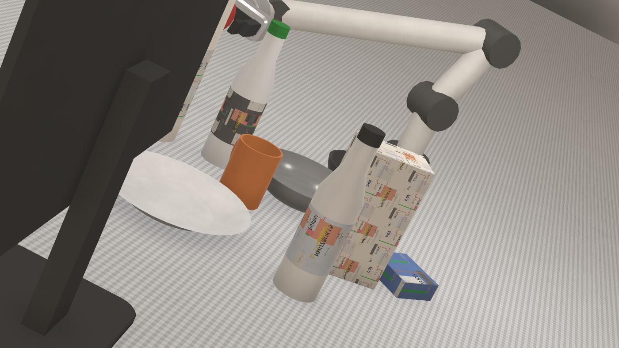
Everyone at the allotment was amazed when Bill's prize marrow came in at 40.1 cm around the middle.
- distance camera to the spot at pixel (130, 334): 113.2 cm
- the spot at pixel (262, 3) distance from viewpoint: 189.4 cm
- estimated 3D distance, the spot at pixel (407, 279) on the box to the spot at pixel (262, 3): 61.1 cm
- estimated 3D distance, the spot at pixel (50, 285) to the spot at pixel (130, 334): 13.3 cm
